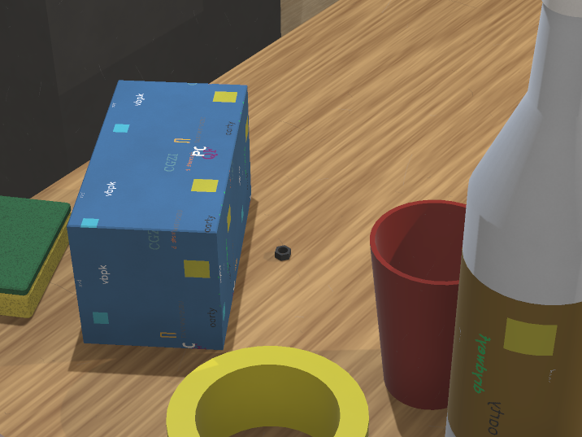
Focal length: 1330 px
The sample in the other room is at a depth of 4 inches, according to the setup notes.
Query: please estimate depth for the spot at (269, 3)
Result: The range from the camera to the spot at (269, 3) is 80.1 inches.
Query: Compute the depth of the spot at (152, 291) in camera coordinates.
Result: Relative to the camera, the spot at (152, 291) sits at a depth of 30.7 inches.
